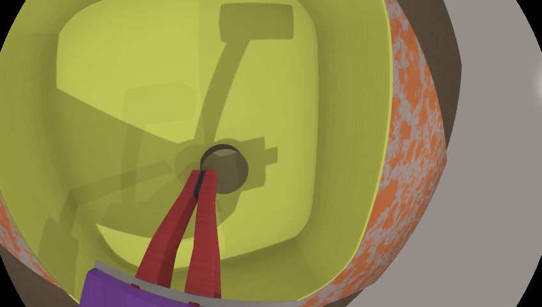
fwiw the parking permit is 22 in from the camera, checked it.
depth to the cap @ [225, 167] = 5.8 in.
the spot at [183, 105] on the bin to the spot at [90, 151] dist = 4 in.
